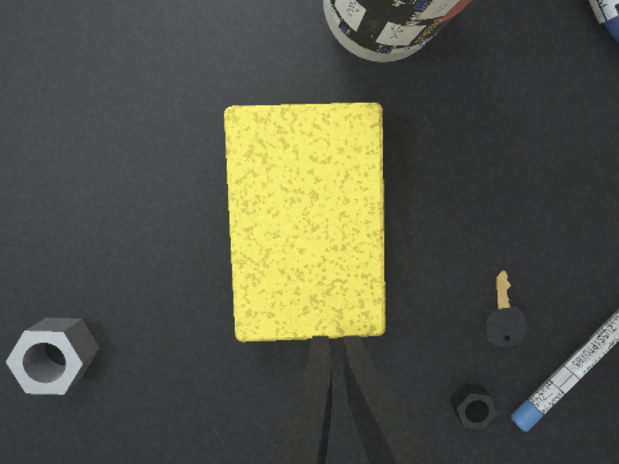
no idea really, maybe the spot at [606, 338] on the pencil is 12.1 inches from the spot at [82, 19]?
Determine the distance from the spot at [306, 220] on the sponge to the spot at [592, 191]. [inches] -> 6.2
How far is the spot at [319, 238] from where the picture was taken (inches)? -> 6.8
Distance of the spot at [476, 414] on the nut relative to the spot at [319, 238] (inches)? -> 5.5
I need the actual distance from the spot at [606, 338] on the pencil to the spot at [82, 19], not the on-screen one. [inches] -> 12.4
